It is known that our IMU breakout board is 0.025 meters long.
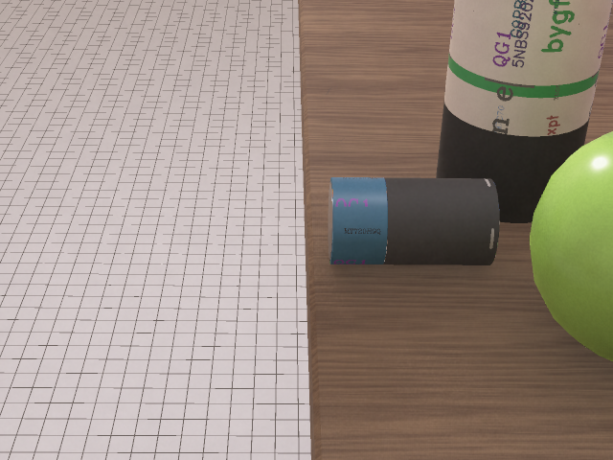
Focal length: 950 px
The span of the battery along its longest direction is 0.06 meters.
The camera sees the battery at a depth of 0.34 meters.
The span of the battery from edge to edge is 0.03 meters.
